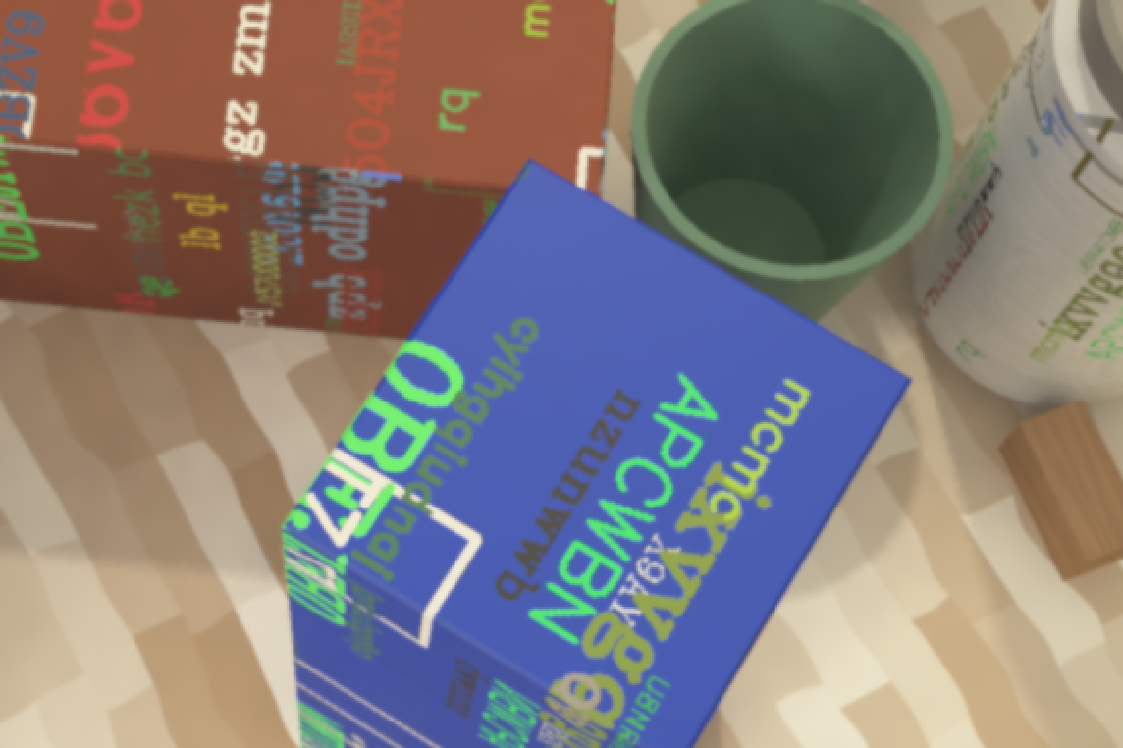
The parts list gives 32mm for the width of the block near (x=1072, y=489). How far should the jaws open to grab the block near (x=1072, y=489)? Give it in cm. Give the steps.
True span = 3.2 cm, as given
So the width is 3.2 cm.
